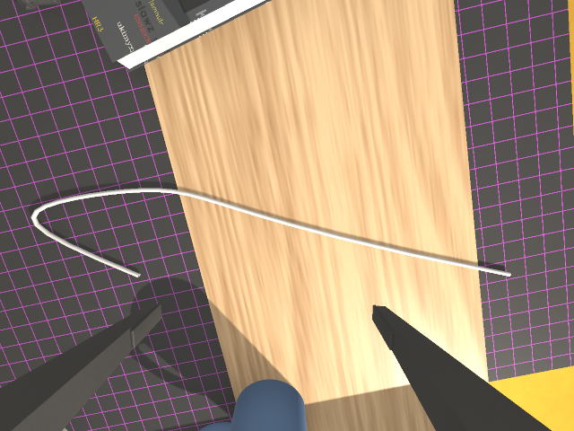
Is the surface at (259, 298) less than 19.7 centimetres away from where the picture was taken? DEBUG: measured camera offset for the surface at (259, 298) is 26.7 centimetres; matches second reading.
No.

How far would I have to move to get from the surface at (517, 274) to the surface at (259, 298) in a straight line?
26.3 centimetres.

